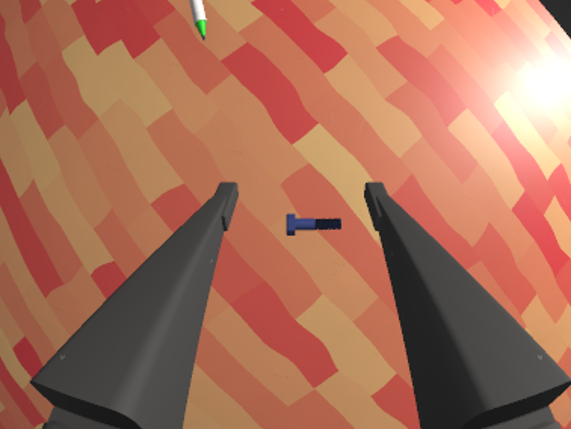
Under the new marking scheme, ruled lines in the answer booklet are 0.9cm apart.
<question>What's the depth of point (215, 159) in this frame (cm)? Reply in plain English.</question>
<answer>21.9cm, roughly.</answer>
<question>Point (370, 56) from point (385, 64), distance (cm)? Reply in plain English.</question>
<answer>About 1.3cm apart.</answer>
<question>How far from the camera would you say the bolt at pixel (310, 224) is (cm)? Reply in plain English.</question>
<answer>Roughly 20.8cm.</answer>
